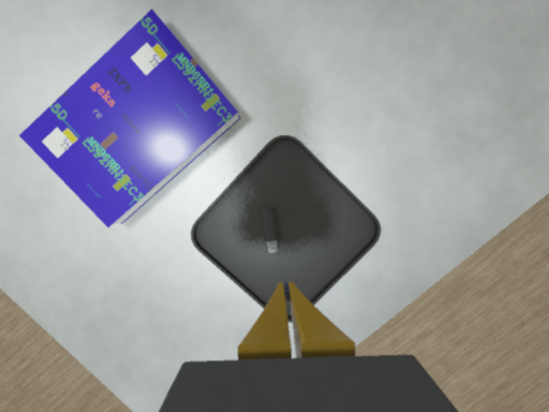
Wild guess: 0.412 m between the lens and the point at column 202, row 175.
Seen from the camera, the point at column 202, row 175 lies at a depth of 0.275 m.
